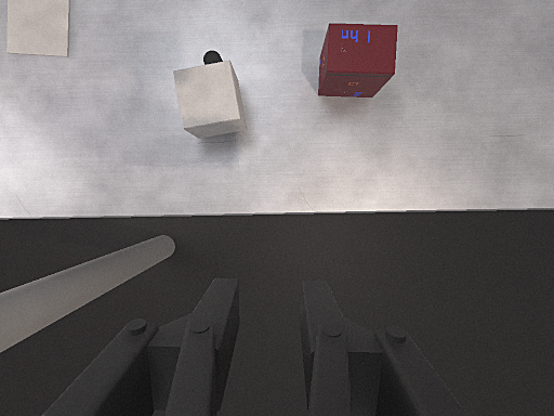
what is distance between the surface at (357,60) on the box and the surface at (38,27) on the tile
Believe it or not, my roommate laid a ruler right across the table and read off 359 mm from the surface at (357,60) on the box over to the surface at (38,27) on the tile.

359 mm

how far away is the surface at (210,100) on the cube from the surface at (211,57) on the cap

approx. 68 mm

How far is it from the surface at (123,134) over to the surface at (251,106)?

approx. 152 mm

